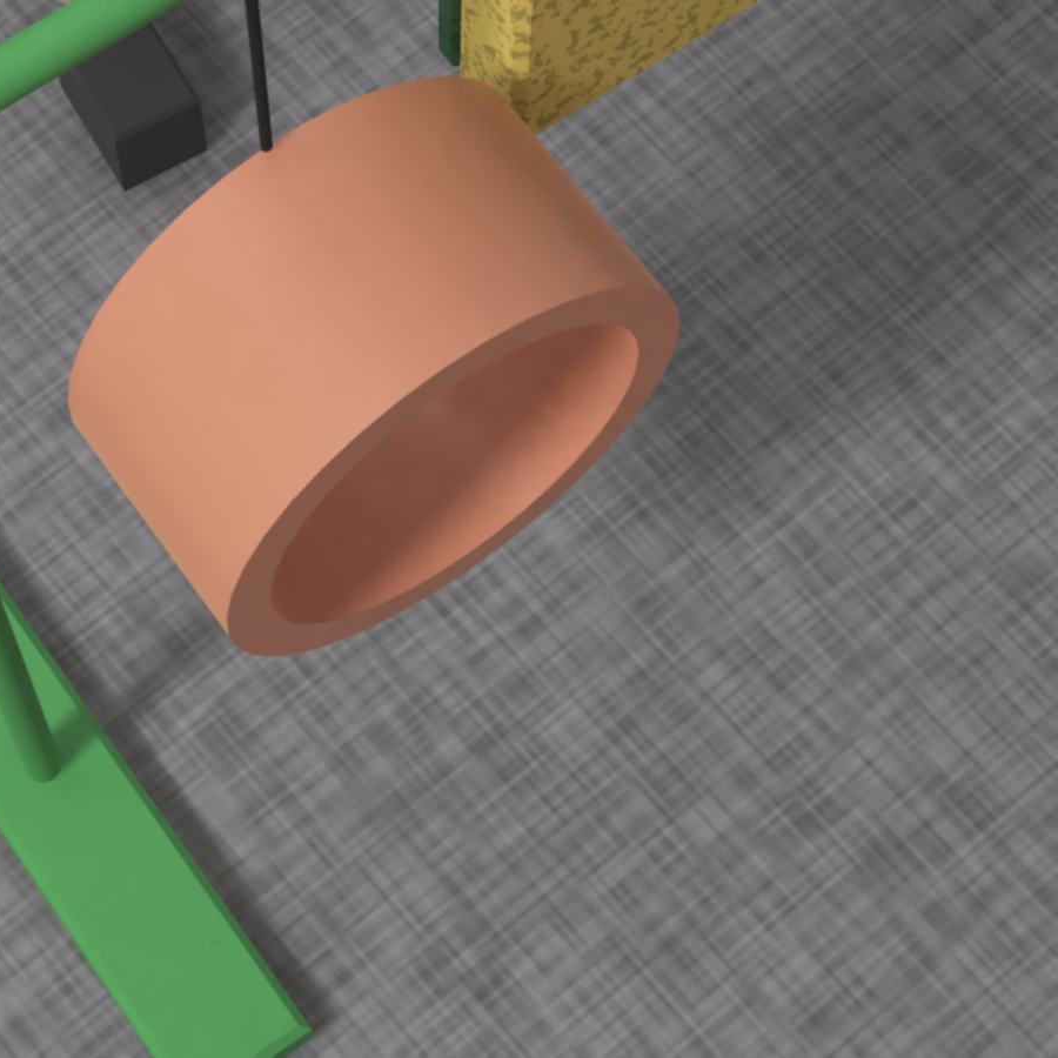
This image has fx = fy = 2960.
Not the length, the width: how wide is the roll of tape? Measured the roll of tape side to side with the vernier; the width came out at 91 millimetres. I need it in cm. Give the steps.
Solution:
True size = 9.1 cm, as given
There's nothing to calculate: the width is 9.1 cm.
